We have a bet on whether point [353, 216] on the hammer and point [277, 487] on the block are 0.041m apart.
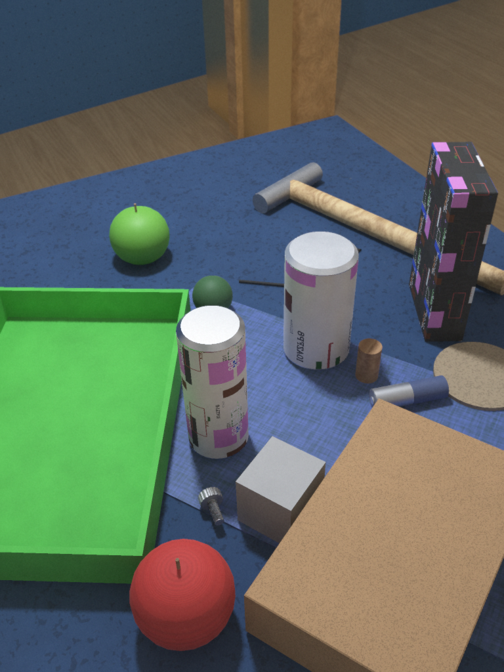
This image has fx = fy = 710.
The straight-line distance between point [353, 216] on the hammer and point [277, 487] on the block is 0.436m.
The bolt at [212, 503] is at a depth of 0.562m.
